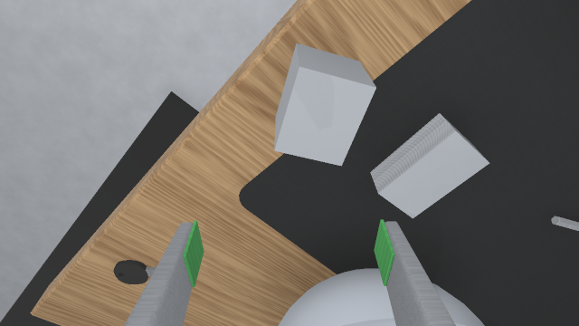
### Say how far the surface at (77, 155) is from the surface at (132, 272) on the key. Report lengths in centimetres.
about 92.9cm

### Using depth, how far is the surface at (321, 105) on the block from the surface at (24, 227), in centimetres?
about 141cm

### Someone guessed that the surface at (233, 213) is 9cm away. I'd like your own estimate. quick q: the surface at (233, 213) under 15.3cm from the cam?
no

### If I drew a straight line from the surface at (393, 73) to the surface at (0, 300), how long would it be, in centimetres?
about 186.9cm

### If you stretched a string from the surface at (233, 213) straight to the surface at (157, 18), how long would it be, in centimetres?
about 73.7cm

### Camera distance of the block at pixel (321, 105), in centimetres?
about 12.7cm

